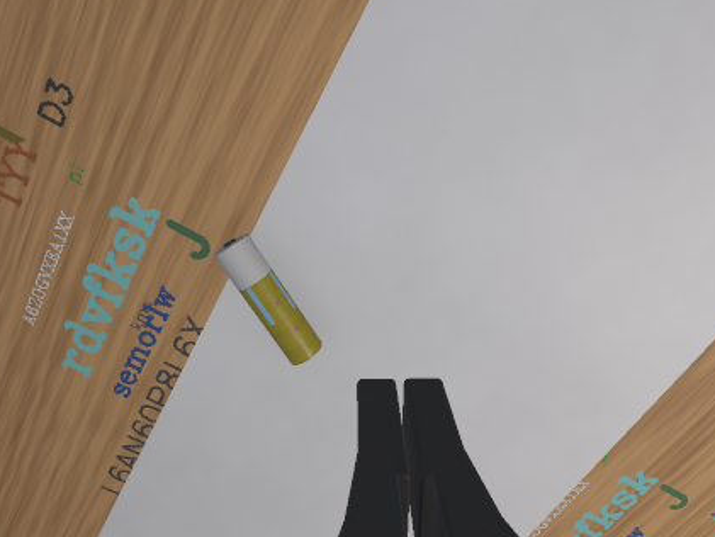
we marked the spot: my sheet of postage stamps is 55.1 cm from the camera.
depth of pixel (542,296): 22.1 cm
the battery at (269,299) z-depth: 20.4 cm
